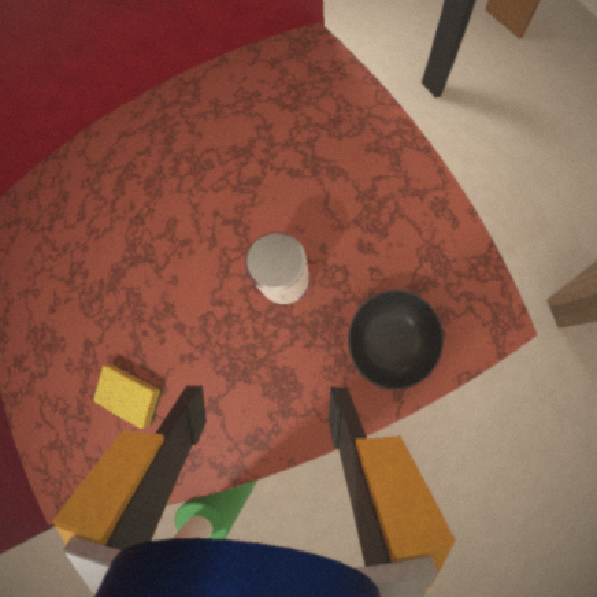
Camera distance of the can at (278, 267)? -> Close to 383 mm.
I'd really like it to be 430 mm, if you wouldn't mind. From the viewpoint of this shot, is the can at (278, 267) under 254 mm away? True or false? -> False
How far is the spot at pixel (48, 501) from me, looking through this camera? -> Estimated at 451 mm.
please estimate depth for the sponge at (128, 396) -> Around 446 mm.
